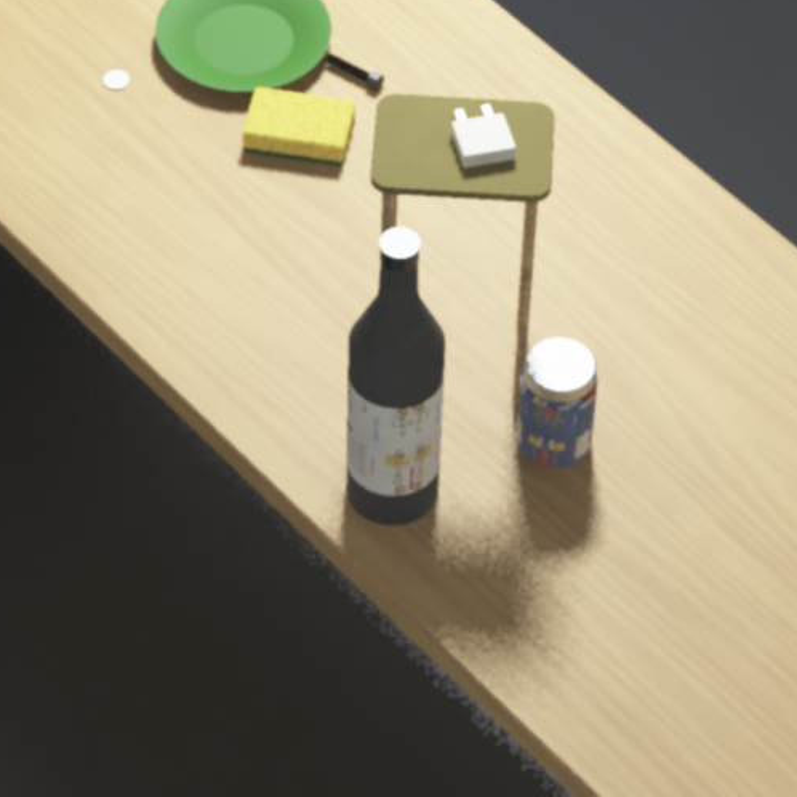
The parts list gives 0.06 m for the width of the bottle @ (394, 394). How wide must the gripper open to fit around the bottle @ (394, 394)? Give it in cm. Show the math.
Real span ~ 6.0 cm (your figure)
Answer: 6.0 cm
